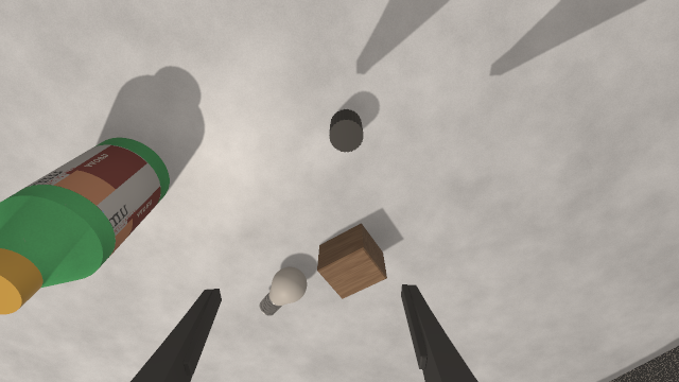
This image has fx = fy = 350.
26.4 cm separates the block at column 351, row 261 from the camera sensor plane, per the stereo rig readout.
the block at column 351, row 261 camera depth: 26.4 cm.
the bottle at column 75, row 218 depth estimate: 18.2 cm.
